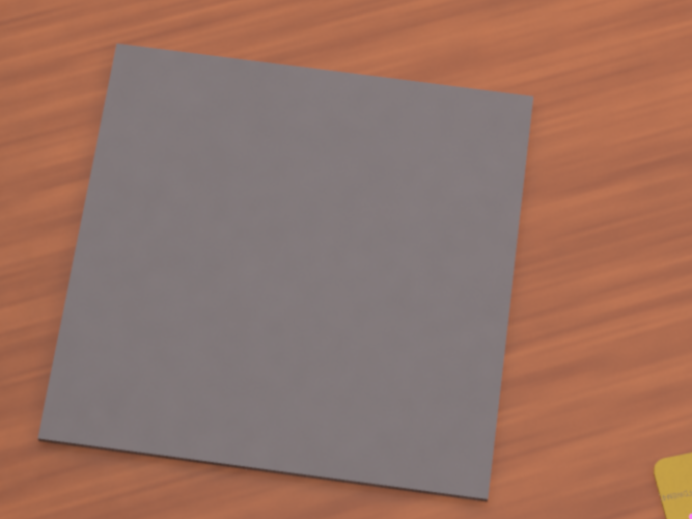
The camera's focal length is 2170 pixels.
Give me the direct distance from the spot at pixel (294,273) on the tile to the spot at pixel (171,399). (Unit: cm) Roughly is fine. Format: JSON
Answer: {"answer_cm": 4}
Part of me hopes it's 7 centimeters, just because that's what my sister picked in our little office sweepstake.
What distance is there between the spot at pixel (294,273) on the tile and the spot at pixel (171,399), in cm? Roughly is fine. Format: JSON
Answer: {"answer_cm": 4}
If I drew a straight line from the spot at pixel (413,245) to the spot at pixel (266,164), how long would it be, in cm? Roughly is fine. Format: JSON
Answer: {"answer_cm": 4}
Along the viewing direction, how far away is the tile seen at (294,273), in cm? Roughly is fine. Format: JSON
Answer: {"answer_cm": 52}
